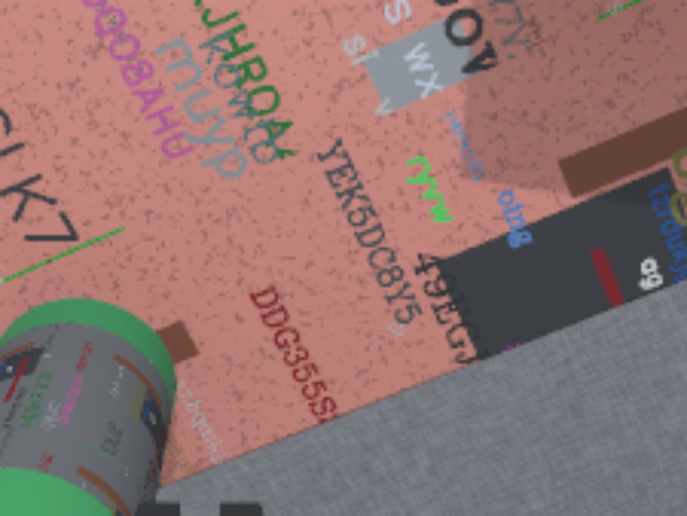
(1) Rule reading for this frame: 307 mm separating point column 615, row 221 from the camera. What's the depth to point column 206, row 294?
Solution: The depth is 312 mm.
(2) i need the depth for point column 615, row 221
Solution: 307 mm, going by the figure you gave.
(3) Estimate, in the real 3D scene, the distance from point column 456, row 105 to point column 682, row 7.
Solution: Straight line: 61 mm.
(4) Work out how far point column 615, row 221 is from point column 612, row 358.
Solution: It comes to 843 mm.
